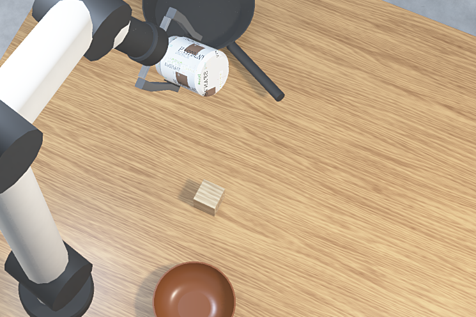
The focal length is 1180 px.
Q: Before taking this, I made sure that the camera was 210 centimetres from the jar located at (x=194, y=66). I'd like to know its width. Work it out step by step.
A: Distance from the camera = 210.0 cm (given)
Opposite edges: (166, 53), (225, 79)
Size in pixels = sqrt((225 - 166)**2 + (79 - 53)**2) = 64 px
True size = distance from the camera * size in pixels / focal length = 210.0 * 64 / 1180 = 11.4 cm
